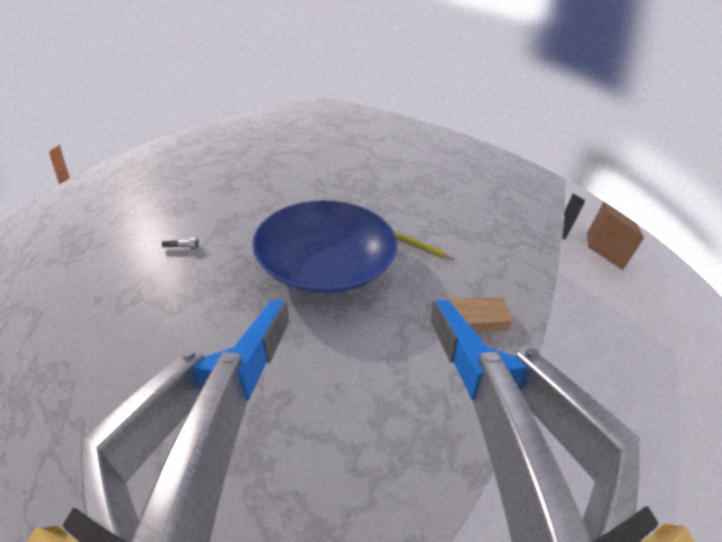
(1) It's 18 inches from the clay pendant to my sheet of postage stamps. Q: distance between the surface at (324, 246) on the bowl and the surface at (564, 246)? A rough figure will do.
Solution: 88 inches
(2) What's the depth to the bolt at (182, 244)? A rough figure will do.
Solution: 12 inches
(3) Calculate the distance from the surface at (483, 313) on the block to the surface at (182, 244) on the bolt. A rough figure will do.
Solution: 14 inches
